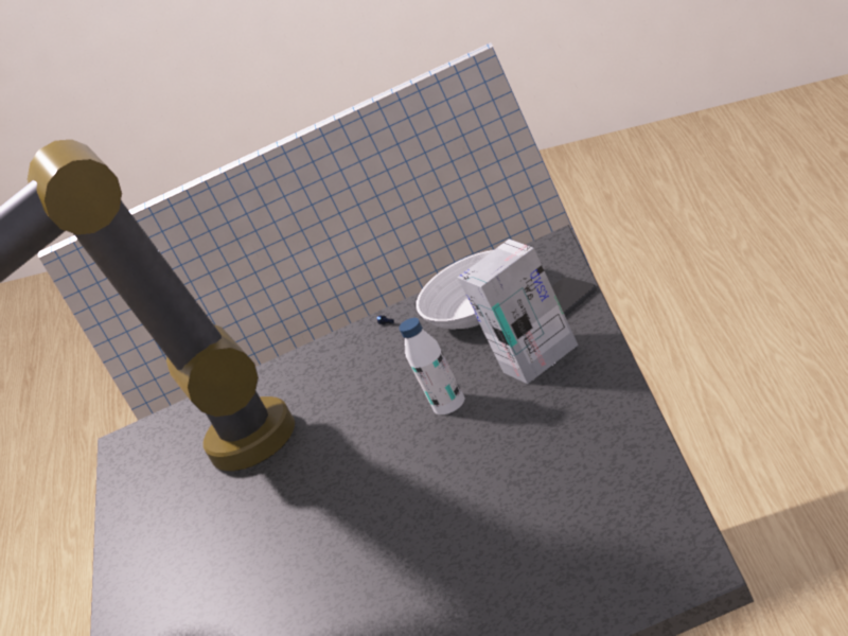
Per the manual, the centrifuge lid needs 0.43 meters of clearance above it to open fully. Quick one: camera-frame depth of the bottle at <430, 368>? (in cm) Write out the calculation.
Physical size ≈ 4.7 cm
Edge pixels: (414, 373), (445, 358)
Size in pixels = √((445 - 414)² + (373 - 358)²) = 34 px
Focal length ≈ 1890 px
Depth = focal length × physical size / size in pixels = 1890 × 4.7 / 34 = 261.3 cm
